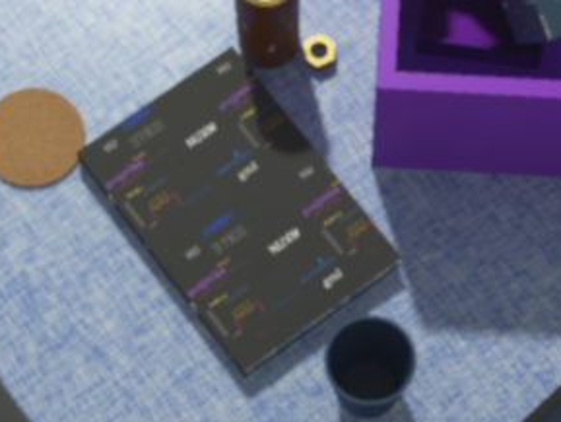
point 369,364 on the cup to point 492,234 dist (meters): 0.15
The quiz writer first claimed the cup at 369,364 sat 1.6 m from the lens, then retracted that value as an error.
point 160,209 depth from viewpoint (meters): 1.68
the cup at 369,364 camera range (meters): 1.66
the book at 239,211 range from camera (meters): 1.68
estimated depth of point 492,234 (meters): 1.69
